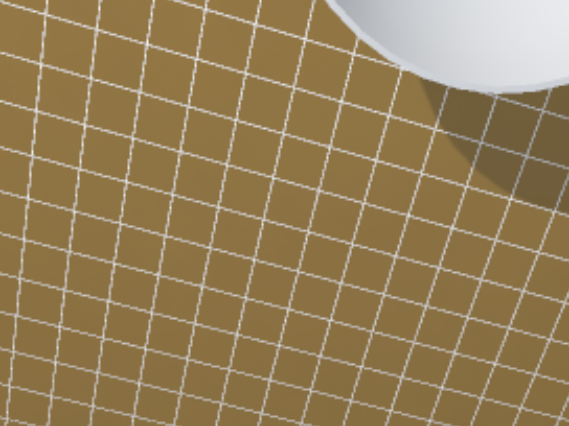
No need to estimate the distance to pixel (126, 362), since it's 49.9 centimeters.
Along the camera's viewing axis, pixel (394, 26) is 37.5 centimeters out.
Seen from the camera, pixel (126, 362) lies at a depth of 49.9 centimeters.
